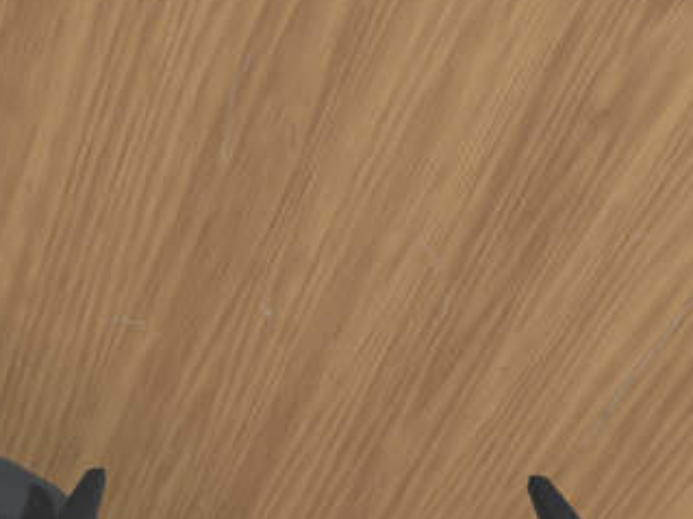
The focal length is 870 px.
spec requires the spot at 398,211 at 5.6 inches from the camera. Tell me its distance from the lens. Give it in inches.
~7.6 inches
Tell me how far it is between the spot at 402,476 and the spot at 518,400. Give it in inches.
~1.4 inches
